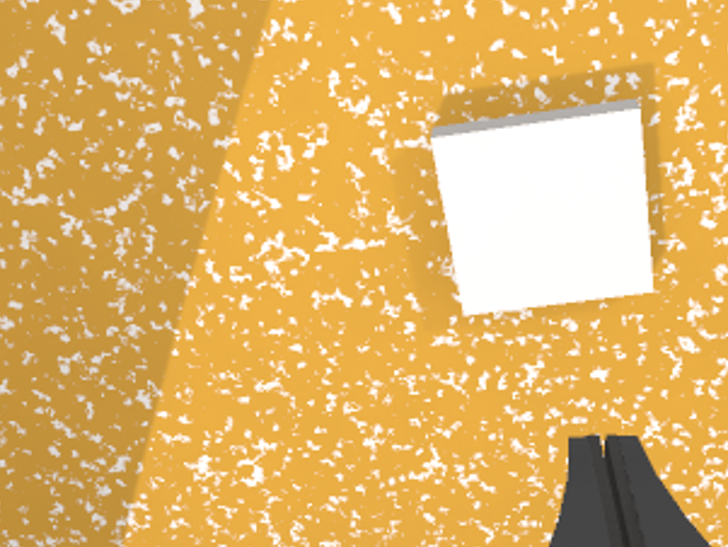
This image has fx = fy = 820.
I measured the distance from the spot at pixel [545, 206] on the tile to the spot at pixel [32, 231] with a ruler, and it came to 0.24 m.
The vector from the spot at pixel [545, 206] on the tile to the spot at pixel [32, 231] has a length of 0.24 m.
